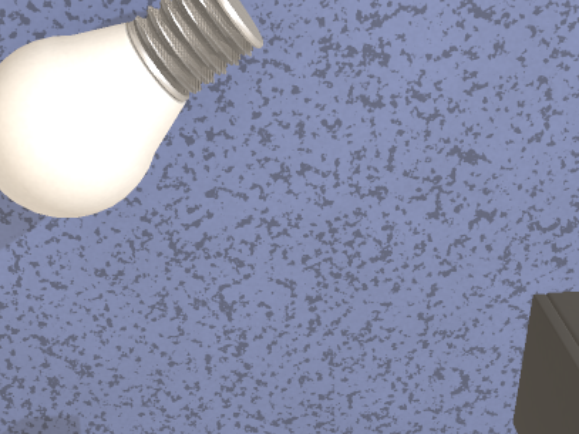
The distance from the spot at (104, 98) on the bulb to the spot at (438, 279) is 7.3 cm.
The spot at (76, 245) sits 15.3 cm from the camera.
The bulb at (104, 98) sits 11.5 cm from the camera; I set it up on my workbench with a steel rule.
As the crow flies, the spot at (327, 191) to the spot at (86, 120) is 4.8 cm.
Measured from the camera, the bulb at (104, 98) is 11.5 cm away.
